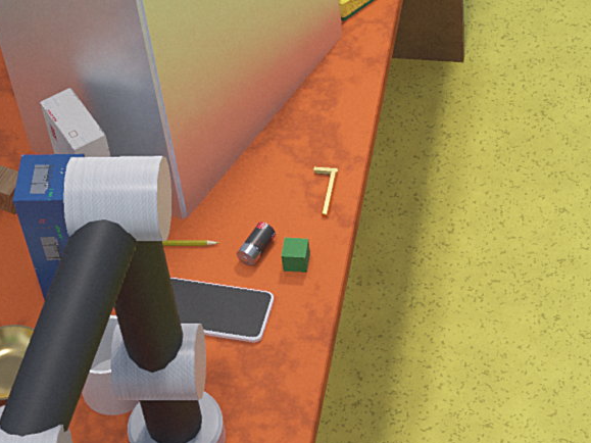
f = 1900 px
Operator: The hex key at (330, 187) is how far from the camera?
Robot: 234 cm
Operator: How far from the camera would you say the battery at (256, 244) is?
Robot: 227 cm
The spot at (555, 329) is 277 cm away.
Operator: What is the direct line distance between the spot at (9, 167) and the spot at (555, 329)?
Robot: 92 cm
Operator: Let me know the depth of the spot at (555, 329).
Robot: 277 cm
